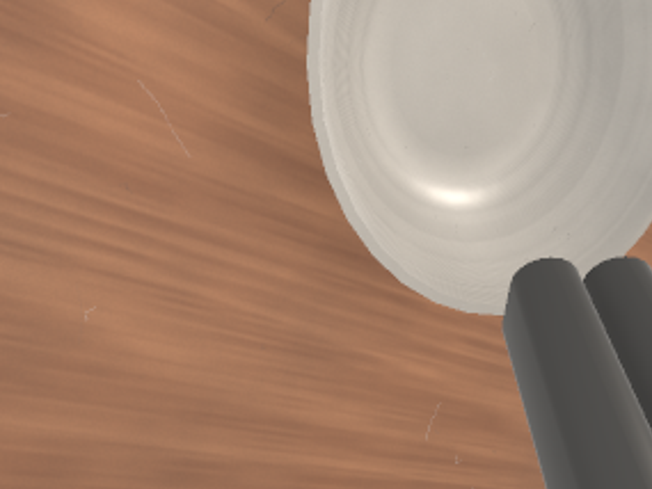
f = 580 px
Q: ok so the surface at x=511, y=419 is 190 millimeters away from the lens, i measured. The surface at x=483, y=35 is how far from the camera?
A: 144 millimeters.
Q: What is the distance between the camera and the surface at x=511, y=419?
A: I'll go with the given 190 millimeters.
